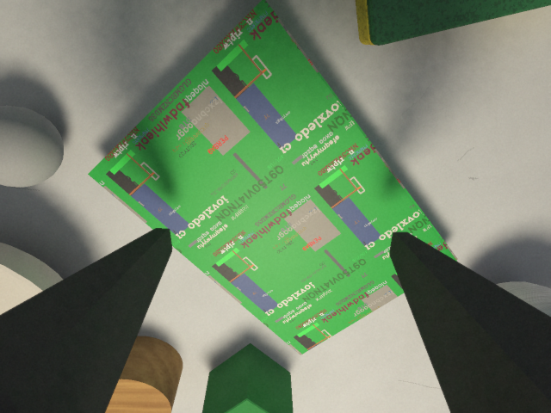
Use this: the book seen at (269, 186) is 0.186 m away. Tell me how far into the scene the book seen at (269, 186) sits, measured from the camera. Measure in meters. 0.186 m
